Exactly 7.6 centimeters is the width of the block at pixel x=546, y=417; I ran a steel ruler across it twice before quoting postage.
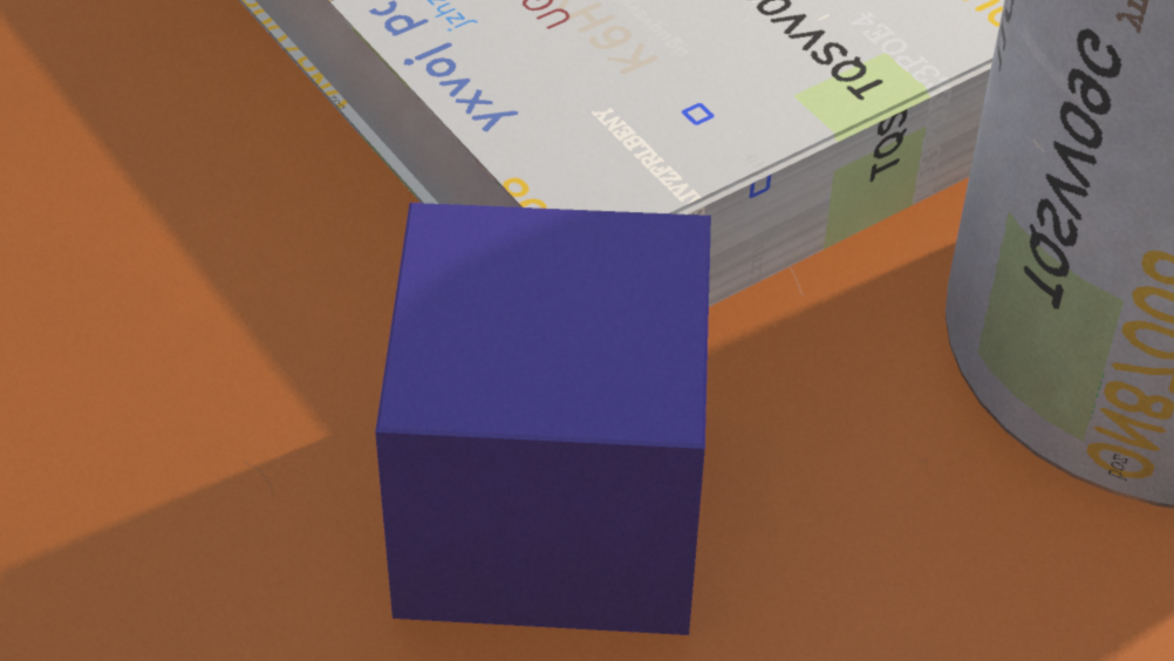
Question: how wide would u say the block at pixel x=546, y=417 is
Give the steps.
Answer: True size = 7.6 cm (your figure)
Answer: 7.6 cm
